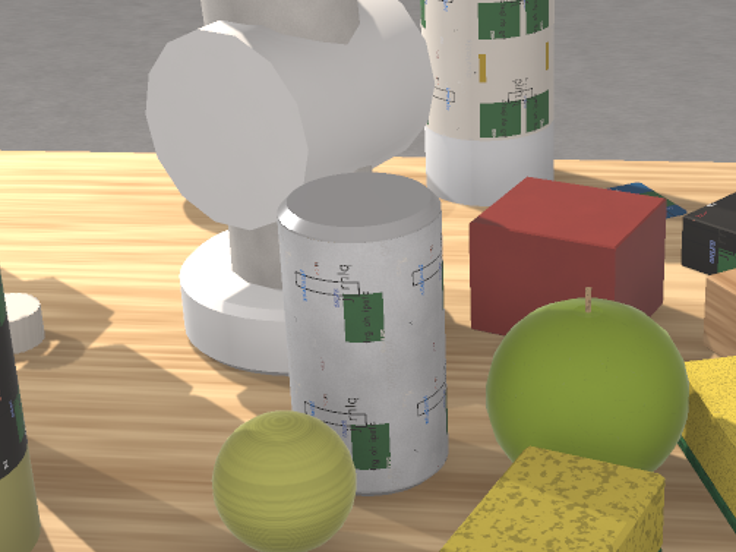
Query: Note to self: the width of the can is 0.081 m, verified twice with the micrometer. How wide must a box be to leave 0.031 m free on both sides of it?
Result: 0.143 m
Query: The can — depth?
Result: 0.859 m
